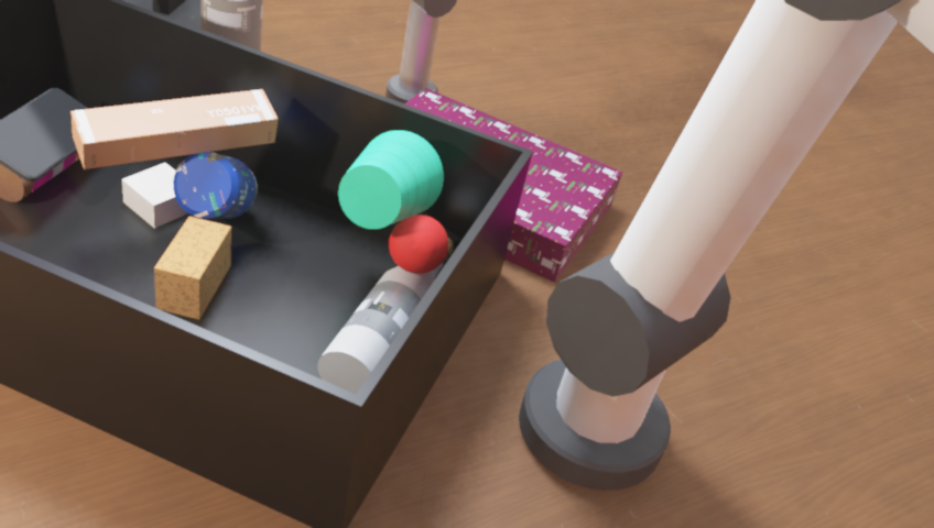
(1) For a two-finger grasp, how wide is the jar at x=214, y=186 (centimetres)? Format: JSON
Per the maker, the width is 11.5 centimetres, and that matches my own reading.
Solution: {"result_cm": 11.5}
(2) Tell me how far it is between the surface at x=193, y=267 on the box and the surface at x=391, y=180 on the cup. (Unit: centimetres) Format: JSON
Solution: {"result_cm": 27.1}
